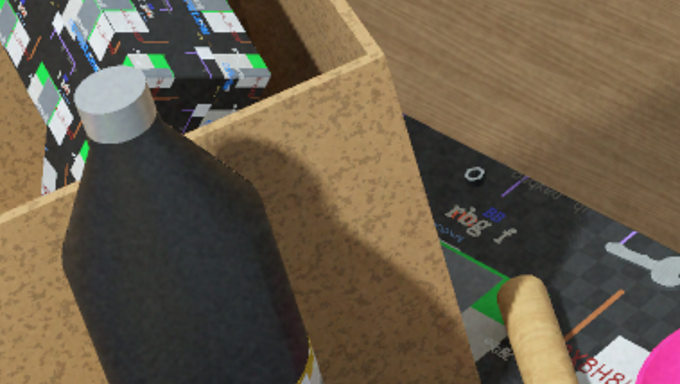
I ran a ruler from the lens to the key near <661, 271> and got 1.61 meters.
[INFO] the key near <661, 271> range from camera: 1.61 meters
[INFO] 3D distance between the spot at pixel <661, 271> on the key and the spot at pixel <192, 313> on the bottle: 0.36 meters
